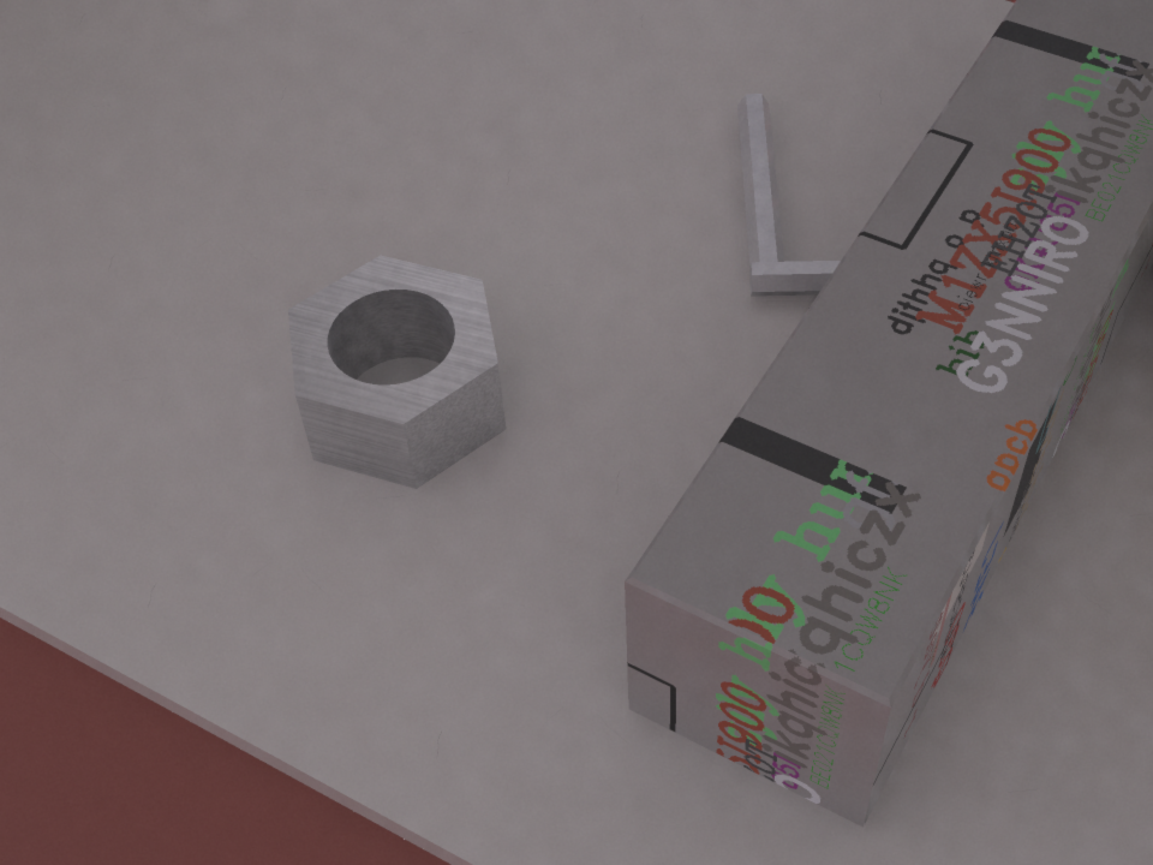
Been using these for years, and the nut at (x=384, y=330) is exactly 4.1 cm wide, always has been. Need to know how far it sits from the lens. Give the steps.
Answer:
Real size ≈ 4.1 cm (your figure)
Endpoints: (294, 390), (495, 354)
Size in pixels = √((495 − 294)² + (390 − 354)²) = 204 px
Focal length ≈ 1590 px
Distance from the camera = focal length × real size / size in pixels = 1590 × 4.1 / 204 = 32.0 cm
